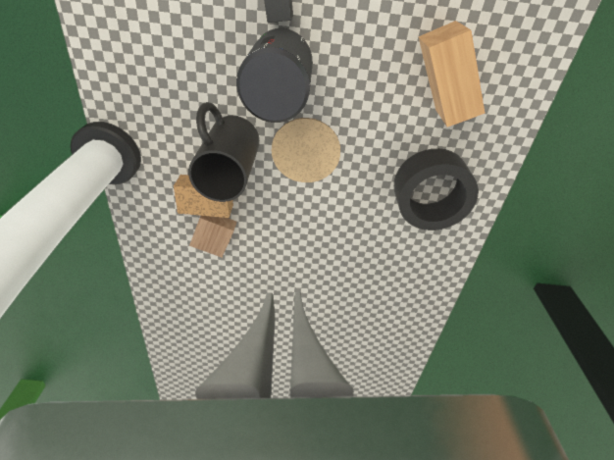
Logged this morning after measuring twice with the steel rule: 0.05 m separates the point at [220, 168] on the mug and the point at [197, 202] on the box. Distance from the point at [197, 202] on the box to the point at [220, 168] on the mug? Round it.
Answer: 0.05 m
